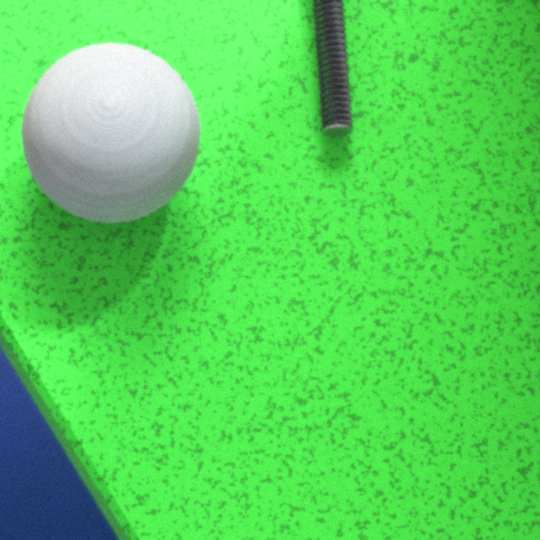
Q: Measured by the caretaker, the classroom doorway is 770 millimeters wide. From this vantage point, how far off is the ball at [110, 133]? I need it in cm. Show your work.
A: True size ≈ 4.2 cm
Endpoints: (47, 69), (173, 195)
Apparent size = sqrt((173 - 47)^2 + (195 - 69)^2) = 178 px
Focal length ≈ 2270 px
Depth = focal length * true size / apparent size = 2270 * 4.2 / 178 = 53.6 cm
